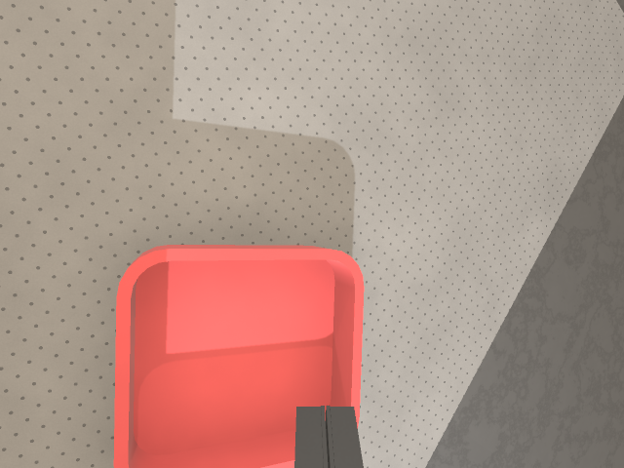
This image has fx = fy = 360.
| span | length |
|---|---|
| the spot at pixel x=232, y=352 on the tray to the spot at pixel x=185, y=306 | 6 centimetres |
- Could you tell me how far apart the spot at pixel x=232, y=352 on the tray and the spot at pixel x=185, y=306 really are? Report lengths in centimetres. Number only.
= 6
